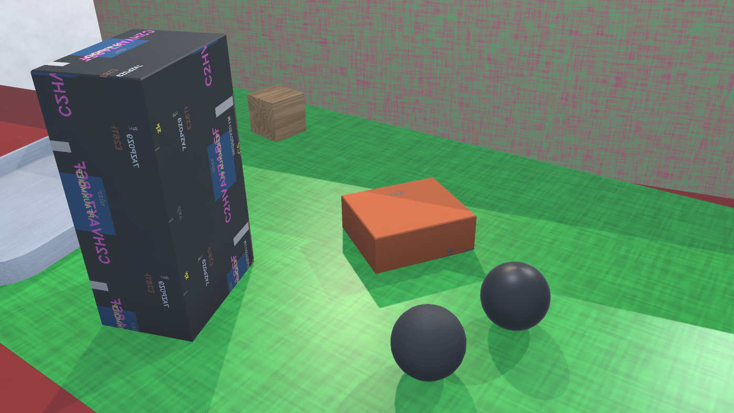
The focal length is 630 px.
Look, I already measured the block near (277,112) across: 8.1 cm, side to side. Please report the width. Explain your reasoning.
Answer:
True span = 8.1 cm, as given
There's nothing to calculate: the width is 8.1 cm.
